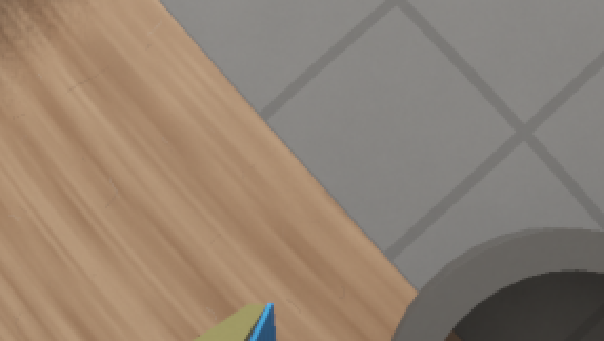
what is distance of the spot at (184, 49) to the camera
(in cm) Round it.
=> 19 centimetres or so.
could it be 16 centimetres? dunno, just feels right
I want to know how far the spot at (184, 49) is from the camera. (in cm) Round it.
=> 19 centimetres or so.
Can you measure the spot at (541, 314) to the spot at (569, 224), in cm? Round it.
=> Looks like 3 centimetres.
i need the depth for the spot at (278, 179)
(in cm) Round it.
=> Close to 18 centimetres.
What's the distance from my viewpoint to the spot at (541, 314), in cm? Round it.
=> About 16 centimetres from the camera.
